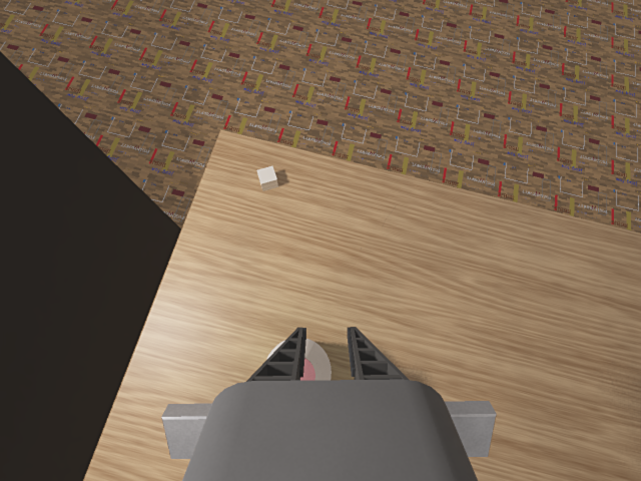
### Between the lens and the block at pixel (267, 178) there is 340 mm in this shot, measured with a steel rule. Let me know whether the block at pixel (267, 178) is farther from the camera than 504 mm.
No

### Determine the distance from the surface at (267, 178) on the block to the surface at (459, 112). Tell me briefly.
I get 1032 mm.

